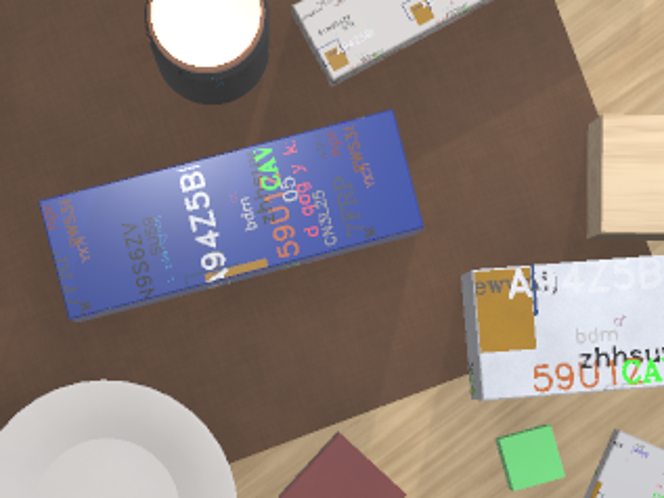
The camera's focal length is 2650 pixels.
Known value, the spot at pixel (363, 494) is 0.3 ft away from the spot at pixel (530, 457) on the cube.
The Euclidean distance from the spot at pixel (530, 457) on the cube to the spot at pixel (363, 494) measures 0.3 ft.
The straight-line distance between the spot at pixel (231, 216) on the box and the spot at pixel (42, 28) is 0.5 ft.
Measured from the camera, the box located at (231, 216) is 4.4 ft away.
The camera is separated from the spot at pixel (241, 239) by 4.4 ft.
